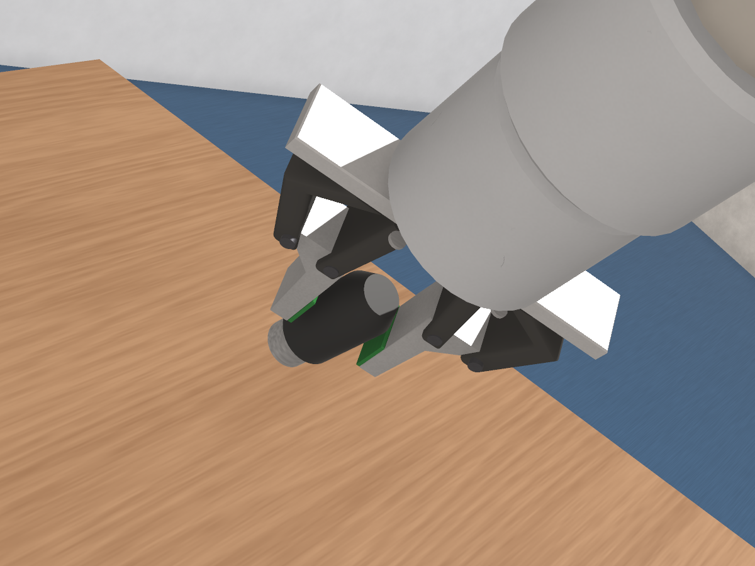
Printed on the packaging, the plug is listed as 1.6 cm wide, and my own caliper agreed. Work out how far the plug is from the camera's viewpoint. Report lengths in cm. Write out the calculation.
Physical size ≈ 1.6 cm (your figure)
Opposite edges: (320, 294), (348, 350)
Size in the image = √((348 − 320)² + (350 − 294)²) = 63 px
Focal length ≈ 1420 px
Depth = focal length × physical size / size in the image = 1420 × 1.6 / 63 = 36.1 cm
